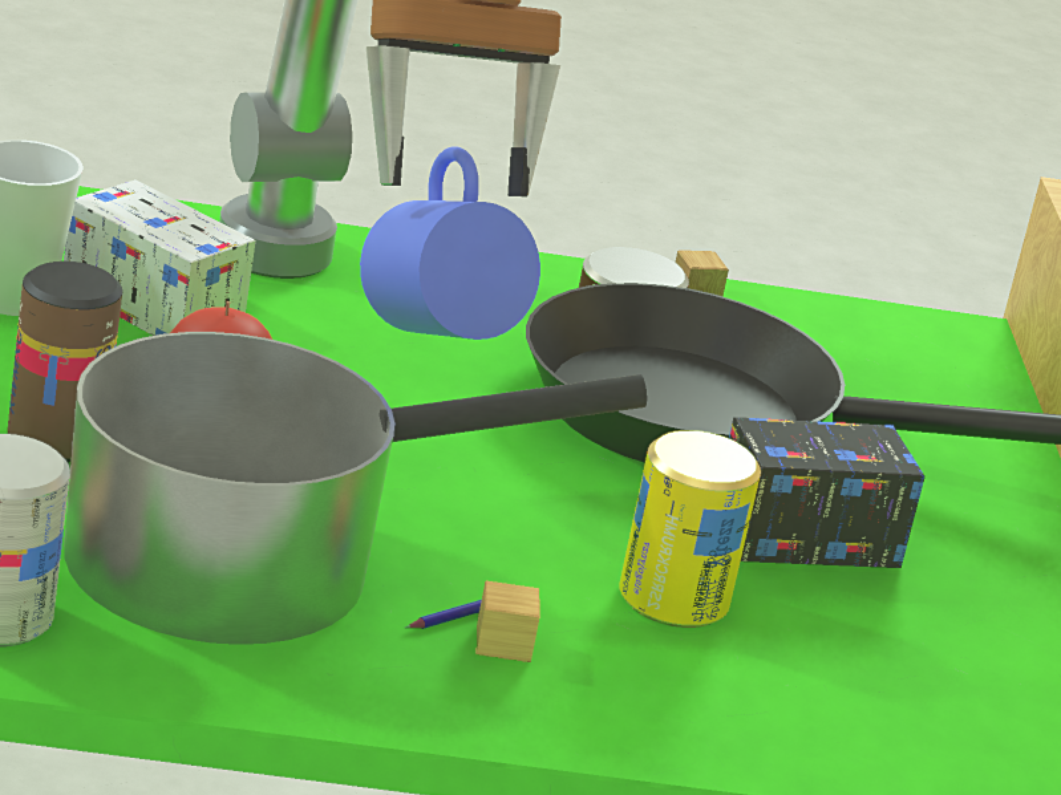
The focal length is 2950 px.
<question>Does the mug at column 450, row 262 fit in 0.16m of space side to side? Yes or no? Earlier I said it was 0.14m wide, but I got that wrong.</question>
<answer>Yes.</answer>
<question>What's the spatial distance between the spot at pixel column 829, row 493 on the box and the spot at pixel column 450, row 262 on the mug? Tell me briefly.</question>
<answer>About 0.3m, straight-line.</answer>
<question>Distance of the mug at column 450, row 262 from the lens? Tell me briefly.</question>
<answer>Estimated at 1.94m.</answer>
